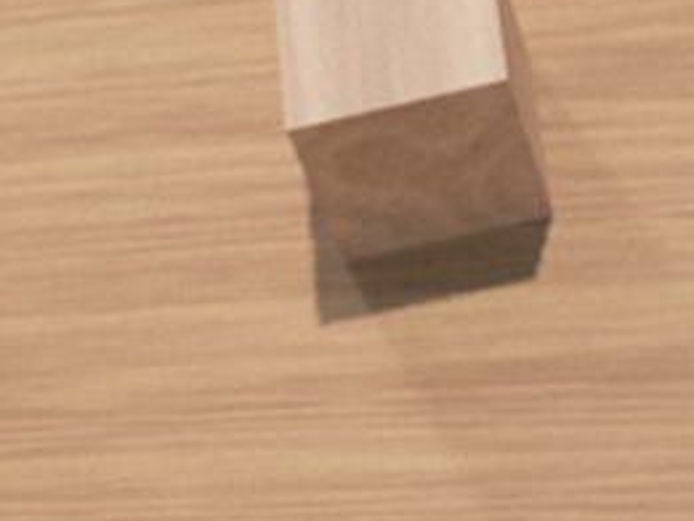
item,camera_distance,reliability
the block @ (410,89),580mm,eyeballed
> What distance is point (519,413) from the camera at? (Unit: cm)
43.8 cm
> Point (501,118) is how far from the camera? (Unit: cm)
43.8 cm
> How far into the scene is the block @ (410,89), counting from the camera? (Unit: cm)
43.5 cm
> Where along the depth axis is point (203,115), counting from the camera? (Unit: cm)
49.2 cm
